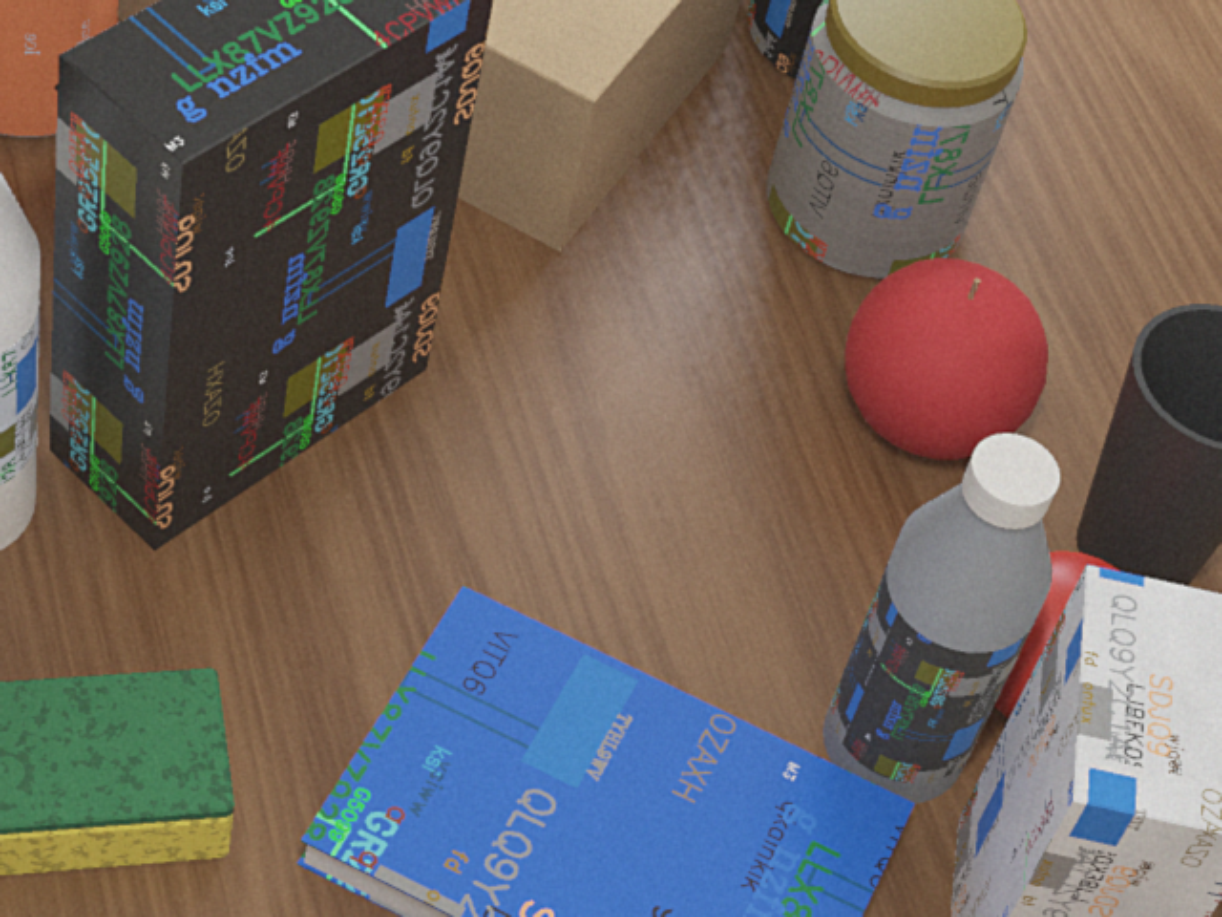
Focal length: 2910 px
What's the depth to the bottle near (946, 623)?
Estimated at 995 mm.
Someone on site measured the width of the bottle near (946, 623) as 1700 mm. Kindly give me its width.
I think there's been a mix-up: it looks like 53 mm, not 1700 mm.
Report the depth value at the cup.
1090 mm or so.
